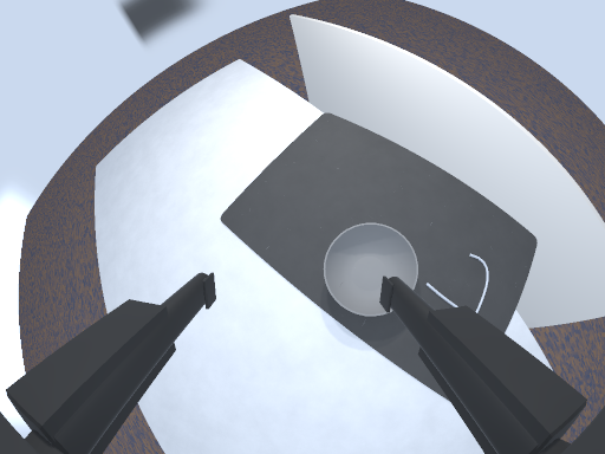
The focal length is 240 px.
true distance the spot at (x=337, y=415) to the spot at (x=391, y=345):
0.163m
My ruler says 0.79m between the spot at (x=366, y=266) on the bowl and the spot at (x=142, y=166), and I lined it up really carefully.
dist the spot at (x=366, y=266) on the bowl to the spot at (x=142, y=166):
0.79m
